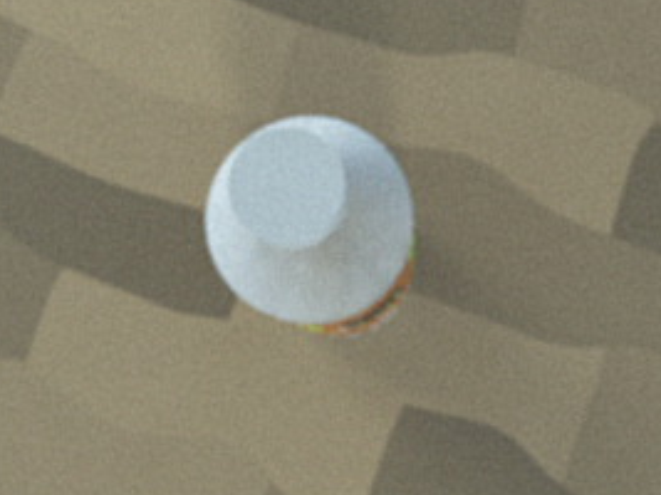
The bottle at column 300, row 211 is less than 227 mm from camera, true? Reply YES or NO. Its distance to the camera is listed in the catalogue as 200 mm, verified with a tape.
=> YES
